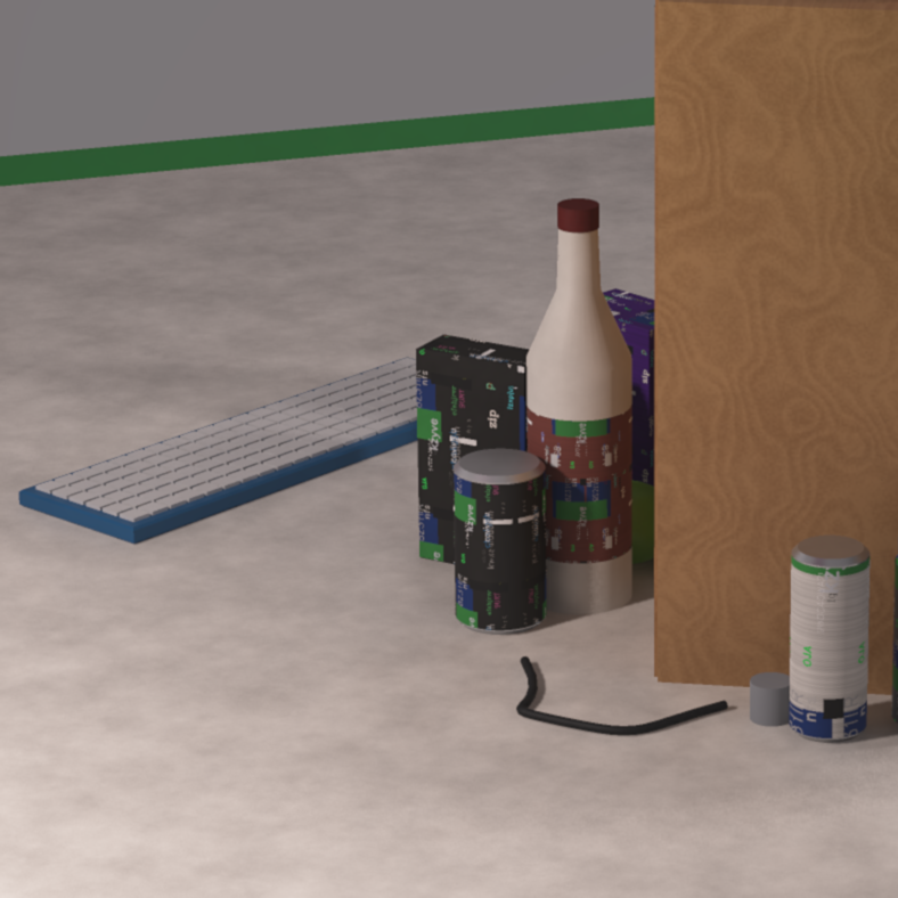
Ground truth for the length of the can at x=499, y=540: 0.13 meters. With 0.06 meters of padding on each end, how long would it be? 0.25 meters
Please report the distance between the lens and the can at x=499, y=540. About 2.92 meters
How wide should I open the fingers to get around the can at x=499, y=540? About 0.06 meters
